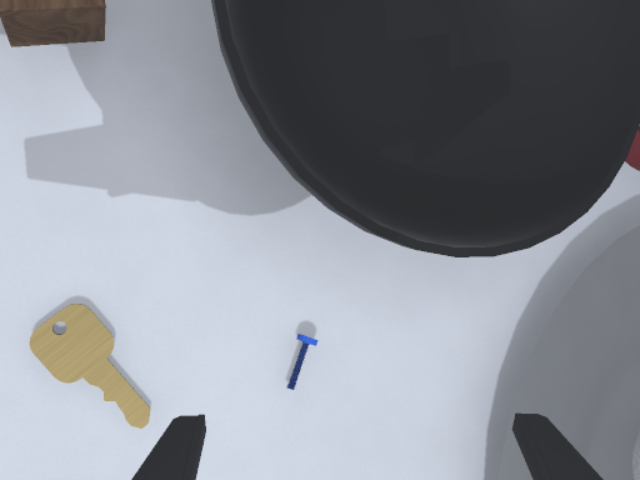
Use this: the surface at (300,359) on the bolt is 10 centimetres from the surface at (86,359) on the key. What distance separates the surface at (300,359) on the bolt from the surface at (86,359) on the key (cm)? 10 centimeters
